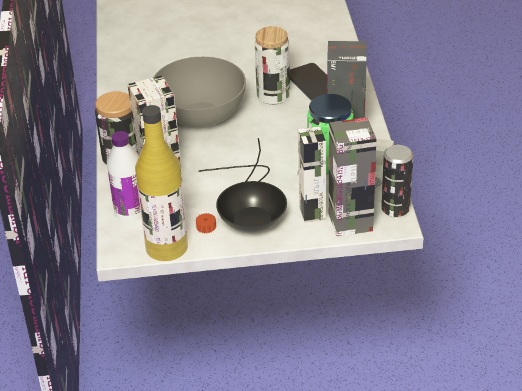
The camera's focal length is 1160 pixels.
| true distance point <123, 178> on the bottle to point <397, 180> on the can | 0.49 m |
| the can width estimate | 0.05 m |
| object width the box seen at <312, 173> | 0.05 m |
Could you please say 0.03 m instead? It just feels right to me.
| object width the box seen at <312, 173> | 0.05 m |
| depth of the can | 2.07 m |
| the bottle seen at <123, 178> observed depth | 2.06 m |
